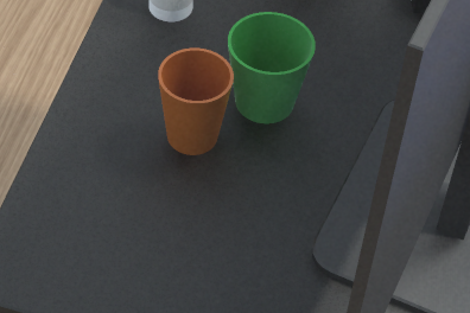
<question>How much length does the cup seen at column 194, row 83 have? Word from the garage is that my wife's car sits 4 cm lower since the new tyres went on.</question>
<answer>9.5 cm end to end.</answer>
